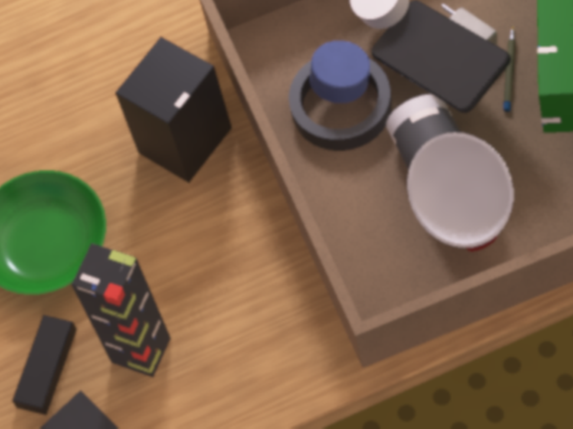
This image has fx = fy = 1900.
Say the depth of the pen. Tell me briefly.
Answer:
Roughly 183 centimetres from the viewpoint.
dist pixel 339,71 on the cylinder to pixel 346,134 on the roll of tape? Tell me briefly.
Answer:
Just about 6 centimetres.
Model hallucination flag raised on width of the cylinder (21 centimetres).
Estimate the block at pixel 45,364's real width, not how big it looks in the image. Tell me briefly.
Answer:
Approximately 3 centimetres.
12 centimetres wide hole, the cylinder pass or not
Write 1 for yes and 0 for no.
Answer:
1
